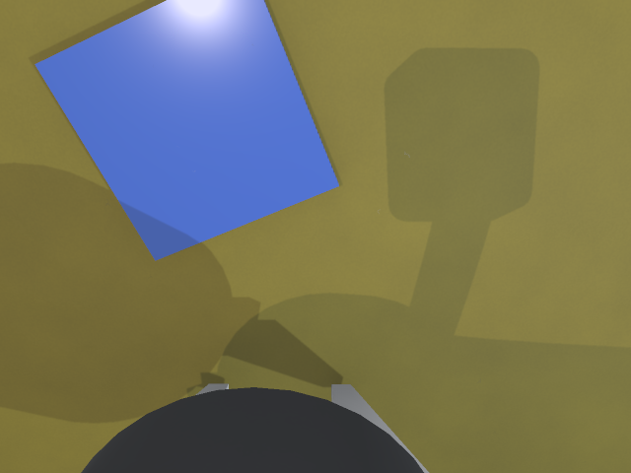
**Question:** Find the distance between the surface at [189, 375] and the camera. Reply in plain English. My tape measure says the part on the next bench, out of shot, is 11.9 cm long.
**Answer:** Estimated at 16.8 cm.

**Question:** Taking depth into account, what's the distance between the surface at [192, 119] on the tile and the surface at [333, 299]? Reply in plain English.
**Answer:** 7.7 cm or so.

